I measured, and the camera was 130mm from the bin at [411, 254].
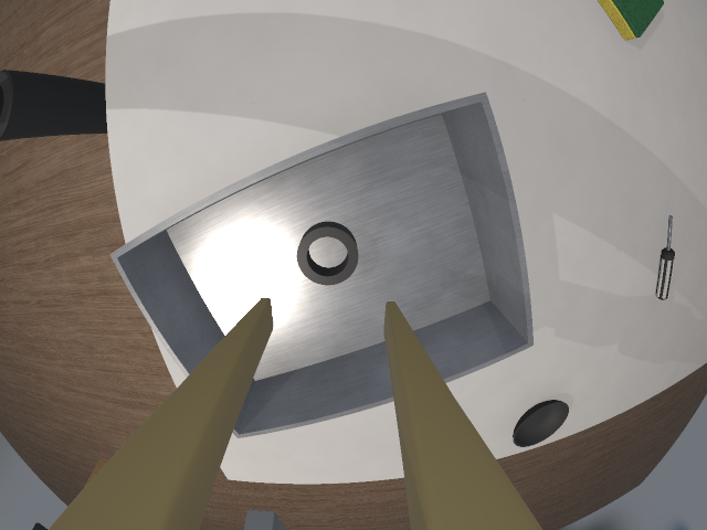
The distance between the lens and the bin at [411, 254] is 130mm.
